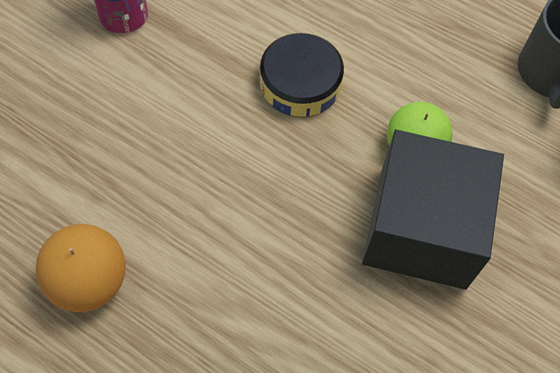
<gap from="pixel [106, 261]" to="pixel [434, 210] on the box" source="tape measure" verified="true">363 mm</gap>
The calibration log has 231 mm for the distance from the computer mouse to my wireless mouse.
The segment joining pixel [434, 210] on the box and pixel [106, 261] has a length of 363 mm.
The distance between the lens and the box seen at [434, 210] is 874 mm.
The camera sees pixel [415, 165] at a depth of 897 mm.
